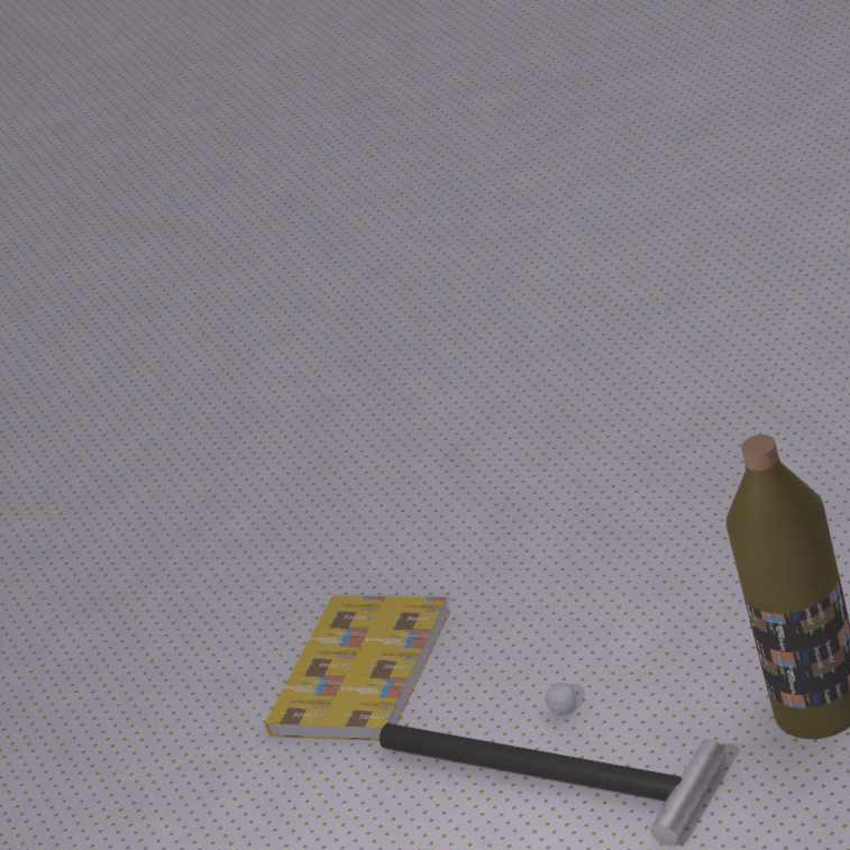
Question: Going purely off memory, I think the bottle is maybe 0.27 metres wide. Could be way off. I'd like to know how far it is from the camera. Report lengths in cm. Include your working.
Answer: True size ≈ 8.5 cm
Opposite edges: (745, 597), (837, 574)
Size in pixels = √((837 − 745)² + (597 − 574)²) = 95 px
Focal length ≈ 2570 px
Depth = focal length × true size ÷ size in pixels = 2570 × 8.5 ÷ 95 = 229.9 cm
